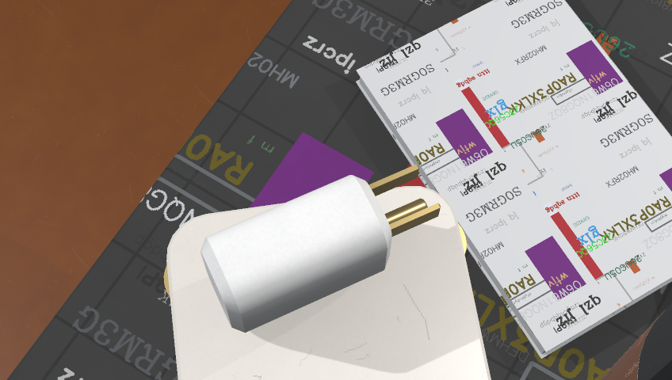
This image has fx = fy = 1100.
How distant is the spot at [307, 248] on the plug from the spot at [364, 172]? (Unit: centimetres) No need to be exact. Approx. 37 cm
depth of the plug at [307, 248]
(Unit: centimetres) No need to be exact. Approx. 28 cm
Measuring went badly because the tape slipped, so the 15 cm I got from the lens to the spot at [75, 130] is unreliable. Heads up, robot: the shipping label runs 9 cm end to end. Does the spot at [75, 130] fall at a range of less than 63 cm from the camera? No
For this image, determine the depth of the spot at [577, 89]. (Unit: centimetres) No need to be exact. Approx. 66 cm
